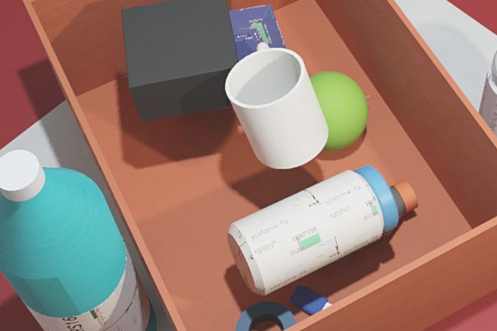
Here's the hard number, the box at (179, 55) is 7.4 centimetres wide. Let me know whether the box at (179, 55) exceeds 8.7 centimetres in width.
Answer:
No.
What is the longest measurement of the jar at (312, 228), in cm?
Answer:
Approx. 11.2 centimetres.
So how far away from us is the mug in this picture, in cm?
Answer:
Approx. 62.8 centimetres.
